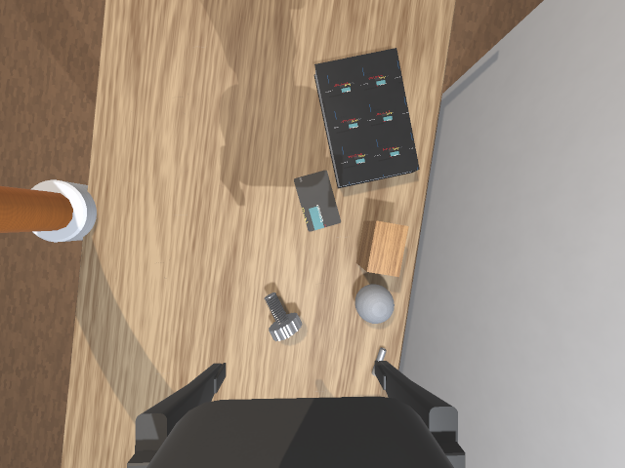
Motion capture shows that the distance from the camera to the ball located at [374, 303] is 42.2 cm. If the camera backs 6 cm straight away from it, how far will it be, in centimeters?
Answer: Going by the figure you gave, it's 48.2 cm.
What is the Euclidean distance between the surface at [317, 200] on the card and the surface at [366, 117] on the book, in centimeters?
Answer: Taking depth into account, the surface at [317, 200] on the card and the surface at [366, 117] on the book are 16.7 cm apart.
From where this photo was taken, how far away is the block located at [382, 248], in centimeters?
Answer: Seen from the camera, the block located at [382, 248] lies at a depth of 39.9 cm.
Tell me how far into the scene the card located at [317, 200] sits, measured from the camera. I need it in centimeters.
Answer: The card located at [317, 200] is at a depth of 47.5 cm.
